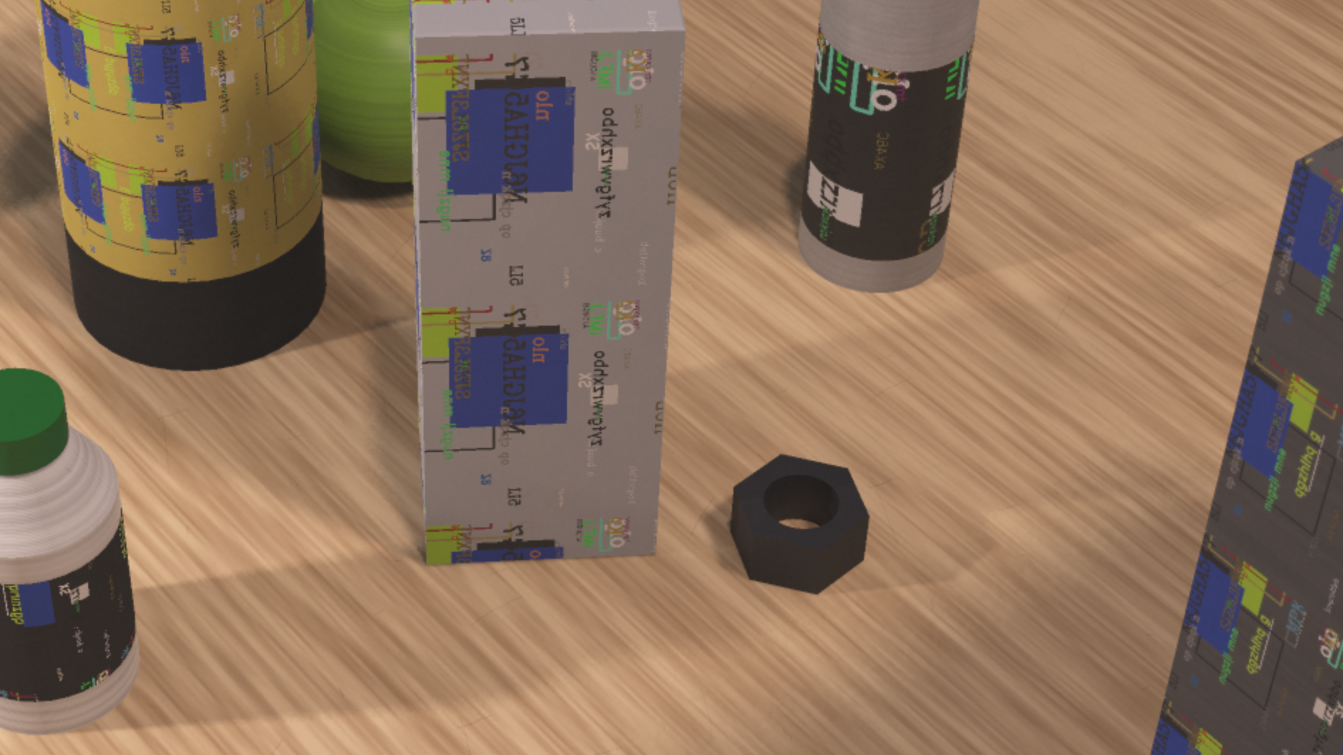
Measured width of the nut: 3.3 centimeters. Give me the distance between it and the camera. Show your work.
Actual size ≈ 3.3 cm (as stated)
Opposite edges: (732, 509), (866, 538)
Size in pixels = √((866 - 732)² + (538 - 509)²) = 137 px
Focal length ≈ 2750 px
Distance = focal length × actual size / size in pixels = 2750 × 3.3 / 137 = 66.2 cm
